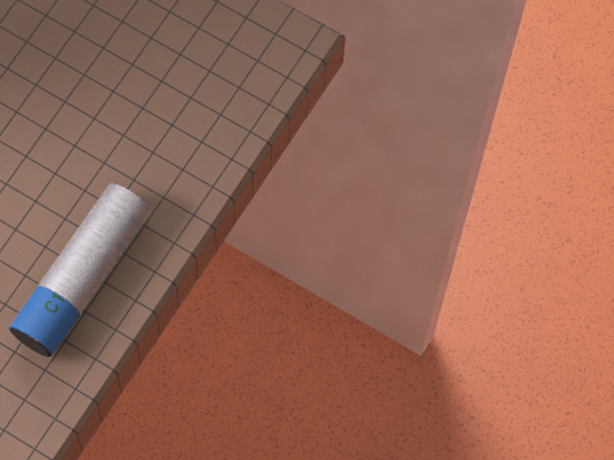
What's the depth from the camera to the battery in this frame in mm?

715 mm

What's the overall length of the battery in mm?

67 mm

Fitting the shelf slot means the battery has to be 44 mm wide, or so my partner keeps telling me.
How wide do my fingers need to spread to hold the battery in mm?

18 mm

